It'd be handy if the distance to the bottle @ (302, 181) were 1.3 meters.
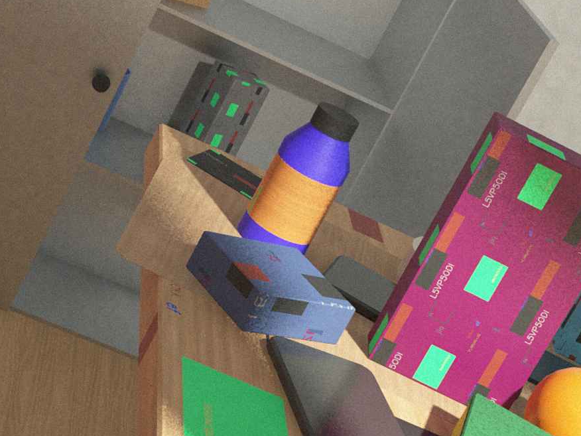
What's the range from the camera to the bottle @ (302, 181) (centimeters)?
around 119.9 cm
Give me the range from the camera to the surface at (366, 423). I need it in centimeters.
around 102.6 cm
